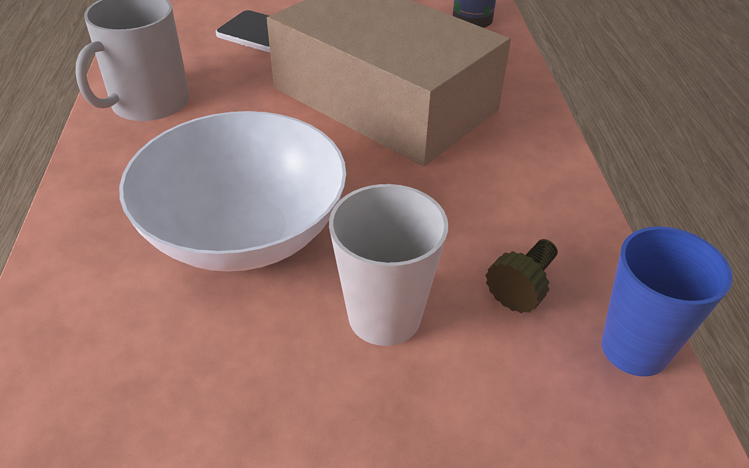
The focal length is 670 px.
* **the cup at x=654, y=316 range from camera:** 447 mm.
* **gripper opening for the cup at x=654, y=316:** 67 mm.
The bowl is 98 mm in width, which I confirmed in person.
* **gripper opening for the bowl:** 98 mm.
